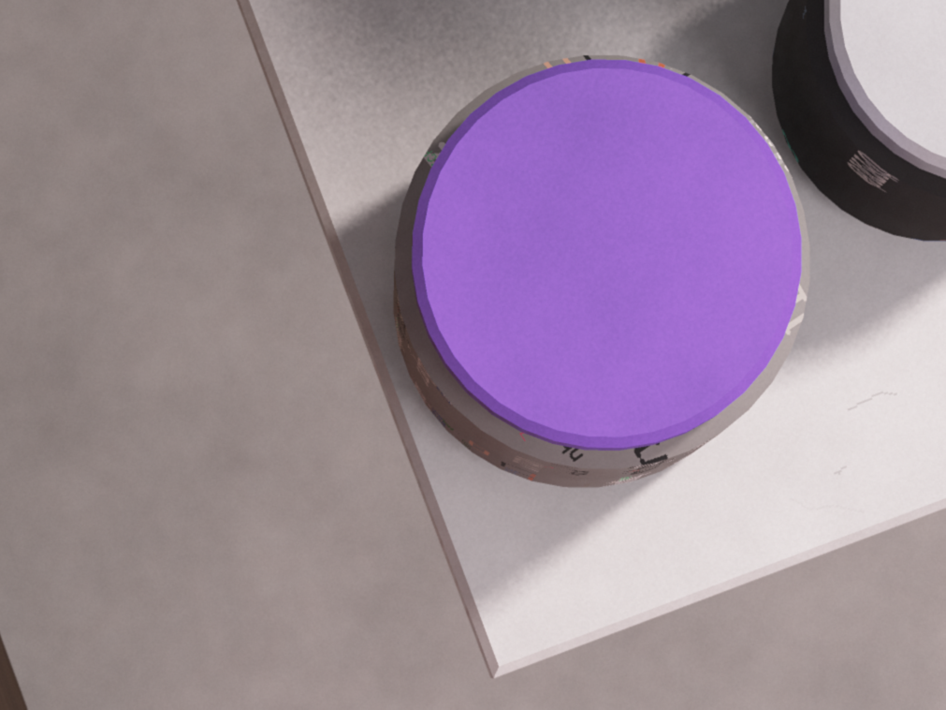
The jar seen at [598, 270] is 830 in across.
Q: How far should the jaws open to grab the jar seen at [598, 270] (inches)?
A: I think there's been a mix-up: it looks like 3.2 in, not 830 in.
